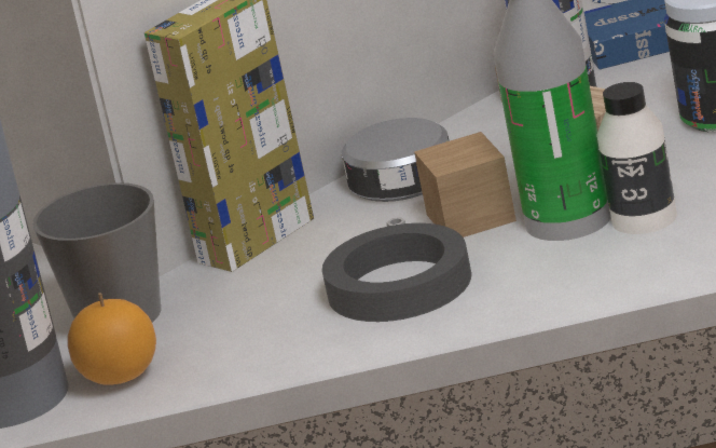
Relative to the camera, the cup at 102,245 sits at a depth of 2.4 metres.
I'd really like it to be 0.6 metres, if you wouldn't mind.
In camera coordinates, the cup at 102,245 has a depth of 2.4 metres.
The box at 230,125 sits 2.5 metres from the camera.
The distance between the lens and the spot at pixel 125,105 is 2.4 metres.
